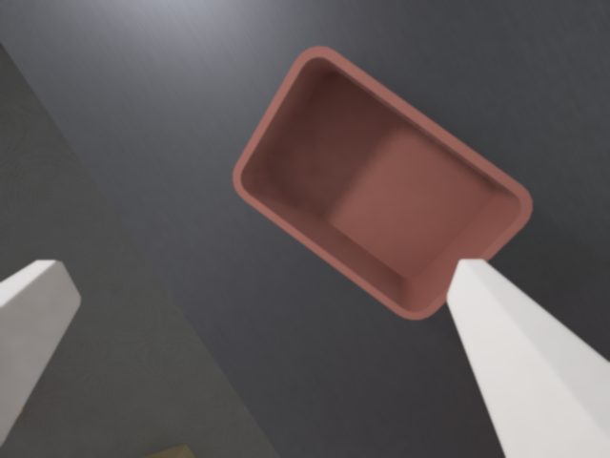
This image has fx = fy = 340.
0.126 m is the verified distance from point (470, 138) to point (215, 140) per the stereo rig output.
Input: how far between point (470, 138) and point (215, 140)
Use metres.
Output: 0.126 m
